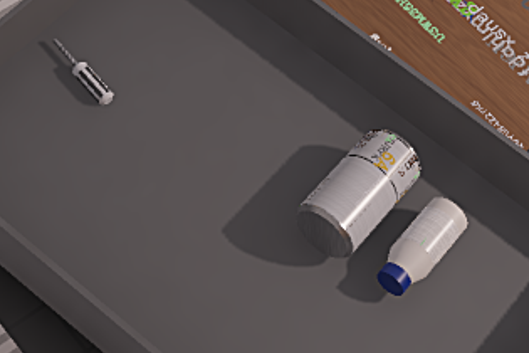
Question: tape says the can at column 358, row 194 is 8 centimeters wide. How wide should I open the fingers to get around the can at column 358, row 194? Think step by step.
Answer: Real span ≈ 8.0 cm (given)
There's nothing to calculate: the width is 8.0 cm.
